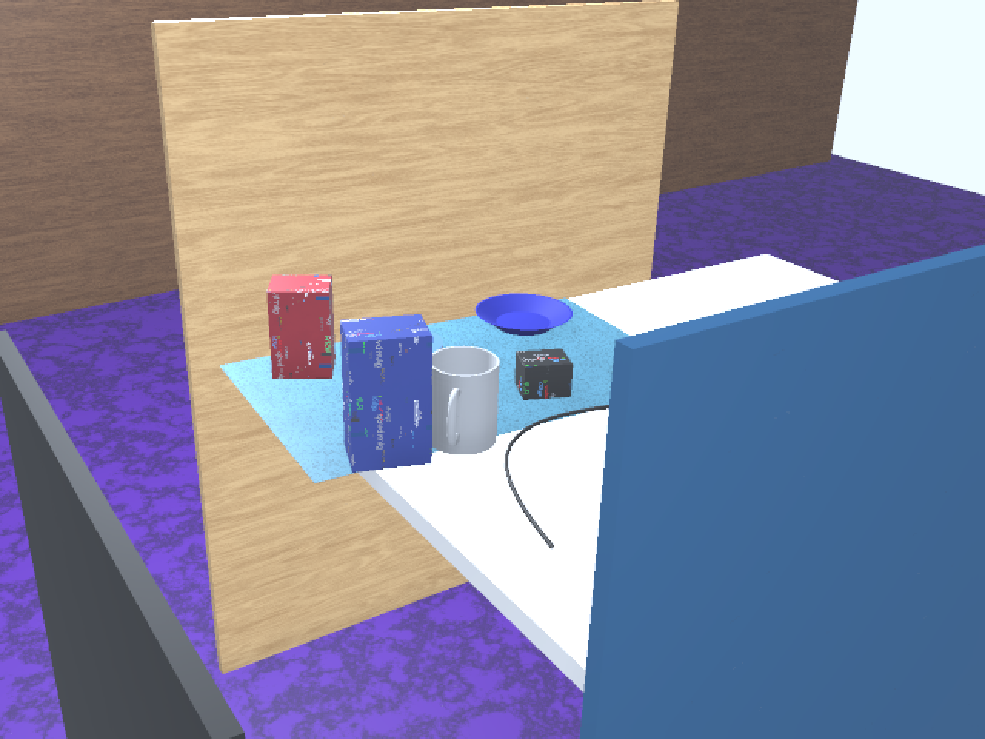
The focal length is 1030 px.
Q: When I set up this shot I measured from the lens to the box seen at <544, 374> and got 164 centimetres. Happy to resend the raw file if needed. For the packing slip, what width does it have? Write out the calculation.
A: Distance from the camera: about 164.0 cm (your figure)
Edges: (515, 376), (571, 372)
Span in pixels = sqrt((571 - 515)^2 + (376 - 372)^2) = 56 px
Physical span = distance from the camera * span in pixels / focal length = 164.0 * 56 / 1030 = 8.9 cm
